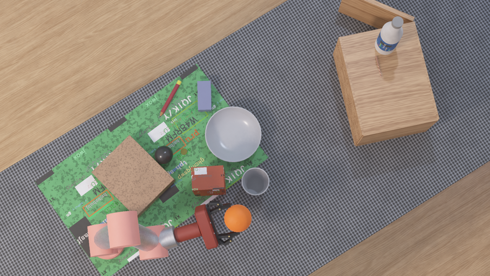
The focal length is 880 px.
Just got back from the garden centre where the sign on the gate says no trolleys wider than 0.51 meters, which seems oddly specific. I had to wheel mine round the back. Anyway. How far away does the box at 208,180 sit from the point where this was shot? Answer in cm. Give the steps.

True size ≈ 9.6 cm
Edges: (192, 181), (224, 179)
Apparent size = √((224 - 192)² + (181 - 179)²) = 32 px
Depth = focal length · true size / apparent size = 880 · 9.6 / 32 = 264.0 cm
